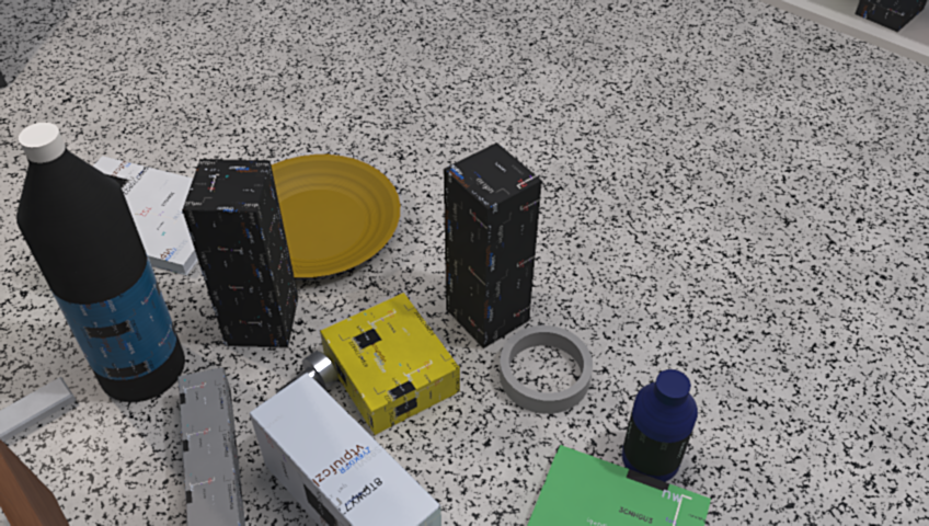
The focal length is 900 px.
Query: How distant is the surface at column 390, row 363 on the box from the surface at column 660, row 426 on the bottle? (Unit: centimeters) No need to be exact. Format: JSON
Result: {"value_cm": 27}
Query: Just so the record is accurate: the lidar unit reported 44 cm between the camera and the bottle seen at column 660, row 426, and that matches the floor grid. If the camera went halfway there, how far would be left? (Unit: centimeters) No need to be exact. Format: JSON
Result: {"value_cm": 22}
